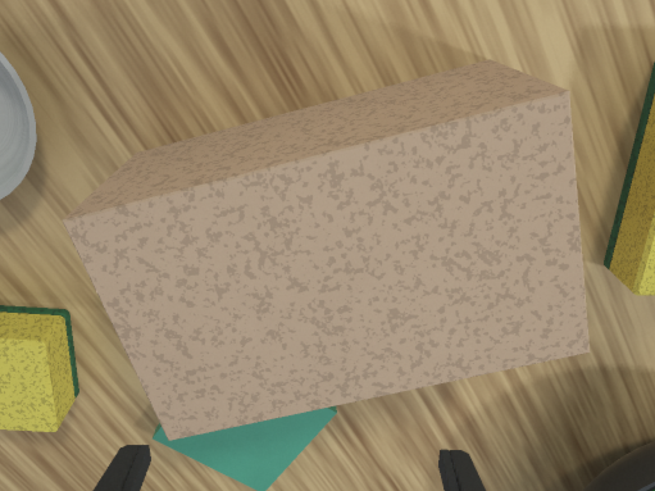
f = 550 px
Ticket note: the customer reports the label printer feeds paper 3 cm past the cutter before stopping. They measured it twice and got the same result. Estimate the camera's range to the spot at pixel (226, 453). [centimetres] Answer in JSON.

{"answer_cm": 36}

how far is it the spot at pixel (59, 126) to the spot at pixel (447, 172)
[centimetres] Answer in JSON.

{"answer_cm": 20}

